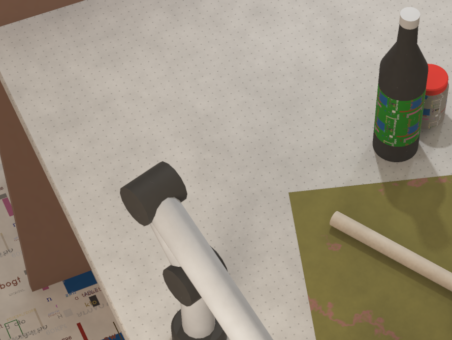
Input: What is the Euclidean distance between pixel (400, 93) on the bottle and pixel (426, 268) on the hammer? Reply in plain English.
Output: Measured point to point, pixel (400, 93) on the bottle and pixel (426, 268) on the hammer are 0.27 meters apart.
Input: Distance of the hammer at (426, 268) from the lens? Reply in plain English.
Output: The hammer at (426, 268) is at a depth of 2.19 meters.
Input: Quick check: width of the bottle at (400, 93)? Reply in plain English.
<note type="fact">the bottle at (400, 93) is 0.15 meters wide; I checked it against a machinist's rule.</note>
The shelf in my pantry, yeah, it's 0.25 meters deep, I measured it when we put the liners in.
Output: The physical width of the bottle at (400, 93) comes out to 0.15 meters.
